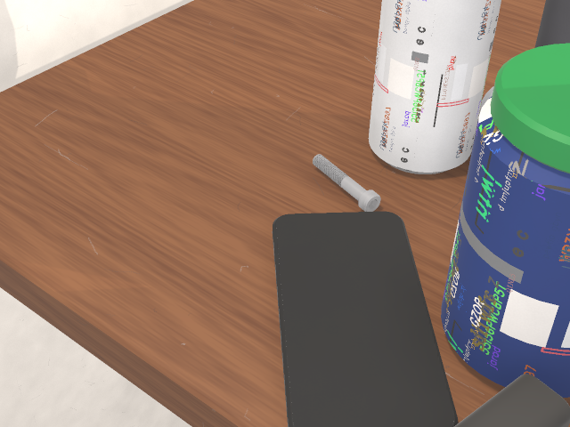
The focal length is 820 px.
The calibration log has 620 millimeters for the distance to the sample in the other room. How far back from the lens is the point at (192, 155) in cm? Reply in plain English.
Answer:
Around 51.4 cm.
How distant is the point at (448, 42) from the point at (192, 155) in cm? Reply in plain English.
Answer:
Around 17.3 cm.
